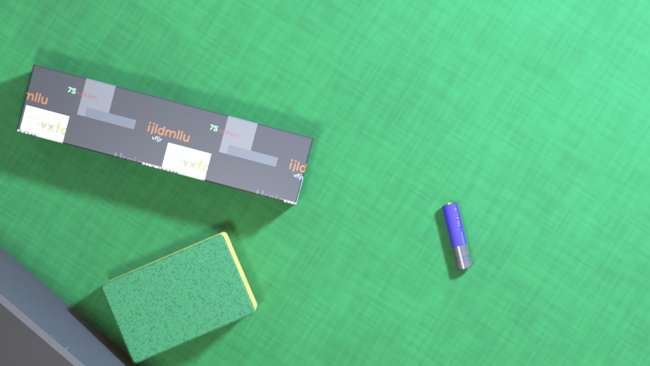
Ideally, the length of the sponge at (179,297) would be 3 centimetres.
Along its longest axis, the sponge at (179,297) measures 9 centimetres.
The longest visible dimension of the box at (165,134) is 19 centimetres.
